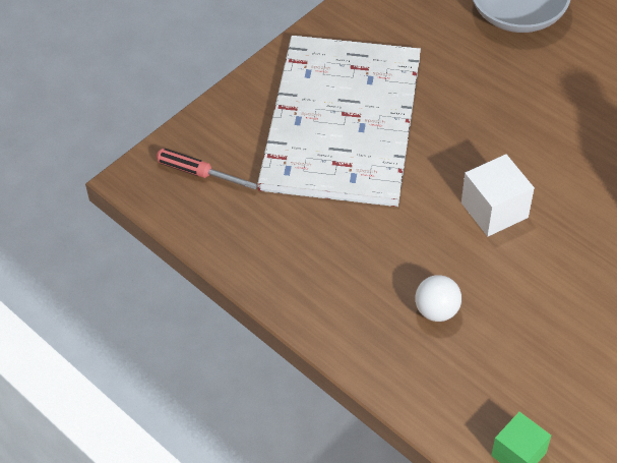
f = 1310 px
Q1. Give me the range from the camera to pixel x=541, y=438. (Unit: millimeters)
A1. 1033 mm

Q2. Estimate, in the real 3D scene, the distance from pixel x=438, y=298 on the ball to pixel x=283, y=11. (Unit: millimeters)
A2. 1510 mm

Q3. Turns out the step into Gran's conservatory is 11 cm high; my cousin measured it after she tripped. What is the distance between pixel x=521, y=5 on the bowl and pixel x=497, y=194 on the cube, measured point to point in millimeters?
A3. 286 mm

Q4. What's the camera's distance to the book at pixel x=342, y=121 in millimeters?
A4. 1256 mm

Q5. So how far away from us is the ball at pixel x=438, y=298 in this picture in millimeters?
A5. 1106 mm

